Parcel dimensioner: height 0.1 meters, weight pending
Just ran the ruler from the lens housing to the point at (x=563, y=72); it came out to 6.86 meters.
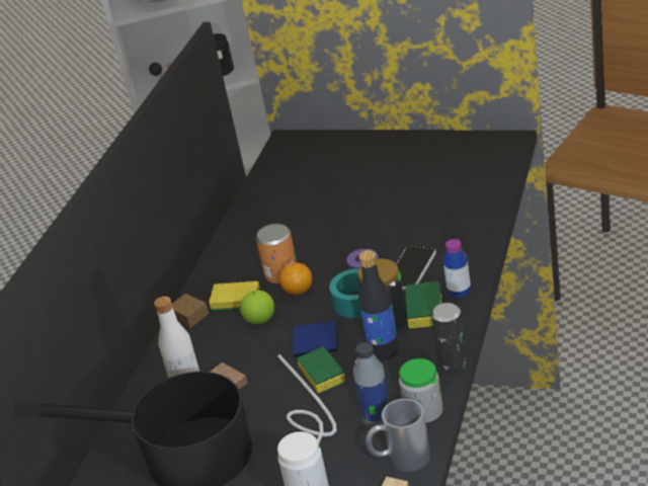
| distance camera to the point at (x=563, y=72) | 6.86 meters |
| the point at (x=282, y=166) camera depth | 4.27 meters |
